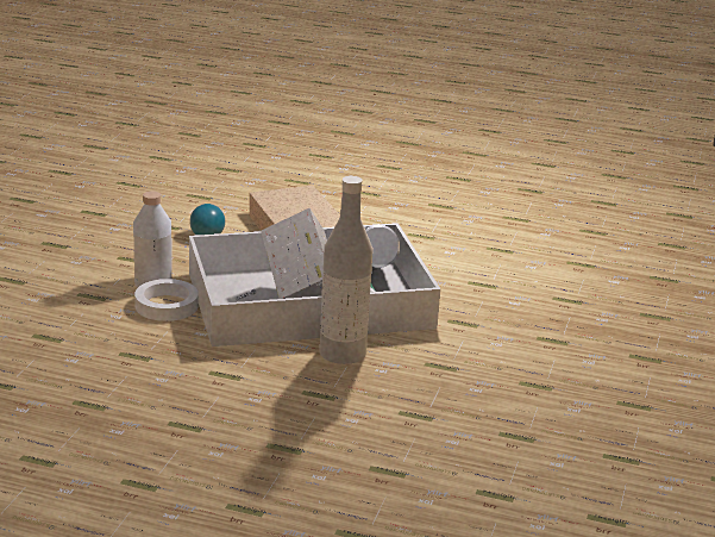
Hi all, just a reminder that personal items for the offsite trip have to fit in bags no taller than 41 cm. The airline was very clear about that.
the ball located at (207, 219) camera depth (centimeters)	249
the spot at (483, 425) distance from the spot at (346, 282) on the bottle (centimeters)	30
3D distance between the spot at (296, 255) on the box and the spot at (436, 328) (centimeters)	26
